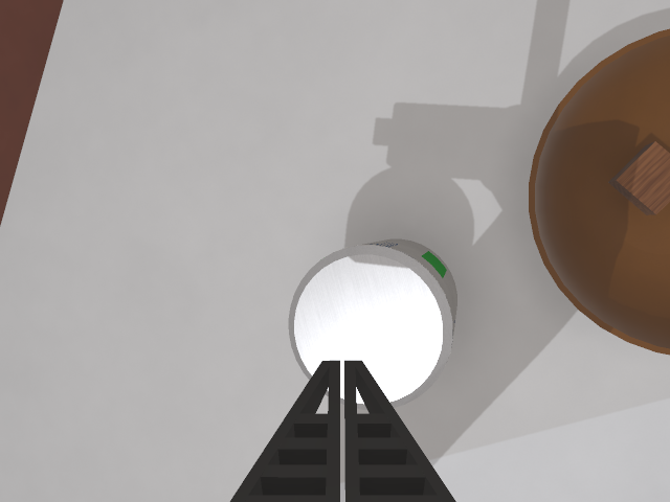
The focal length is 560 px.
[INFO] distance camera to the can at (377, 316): 24.1cm
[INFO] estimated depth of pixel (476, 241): 33.7cm
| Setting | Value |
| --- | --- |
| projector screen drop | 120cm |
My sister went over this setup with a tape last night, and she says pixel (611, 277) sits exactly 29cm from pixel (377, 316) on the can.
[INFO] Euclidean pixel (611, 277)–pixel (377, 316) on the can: 29cm
